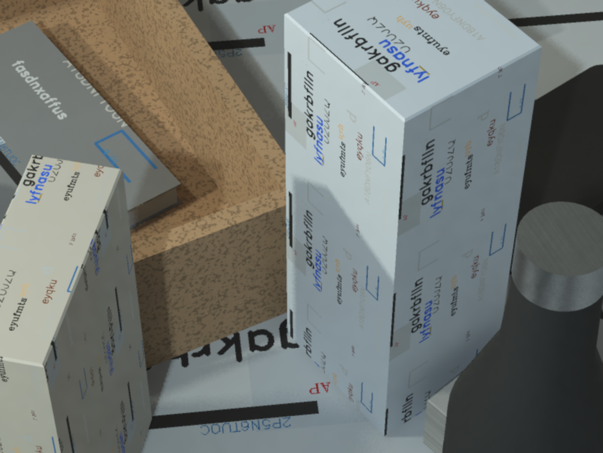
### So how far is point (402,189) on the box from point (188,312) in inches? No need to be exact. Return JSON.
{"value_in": 7}

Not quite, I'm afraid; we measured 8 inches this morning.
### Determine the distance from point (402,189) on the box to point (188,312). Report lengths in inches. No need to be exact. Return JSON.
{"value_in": 8}

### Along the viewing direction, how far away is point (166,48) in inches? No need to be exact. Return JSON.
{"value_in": 40}

